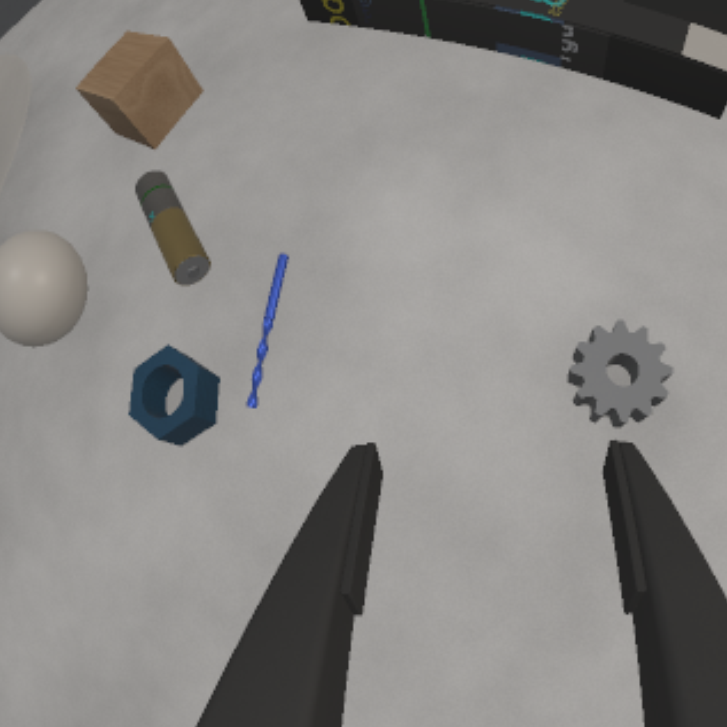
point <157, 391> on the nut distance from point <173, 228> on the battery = 5.5 centimeters.
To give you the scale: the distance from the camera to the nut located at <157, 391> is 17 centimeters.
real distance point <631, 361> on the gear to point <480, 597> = 7.6 centimeters.
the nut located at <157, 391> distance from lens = 17 centimeters.
